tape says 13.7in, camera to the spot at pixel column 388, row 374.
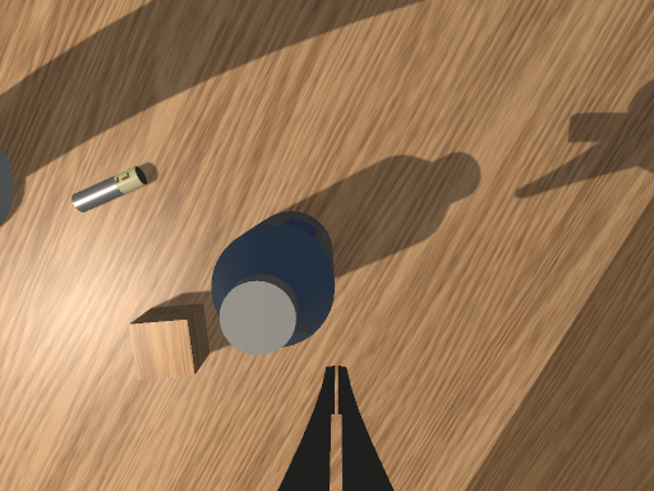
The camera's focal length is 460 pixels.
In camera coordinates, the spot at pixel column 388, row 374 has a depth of 13.7in.
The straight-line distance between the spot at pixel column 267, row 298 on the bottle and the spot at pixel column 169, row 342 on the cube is 6.2in.
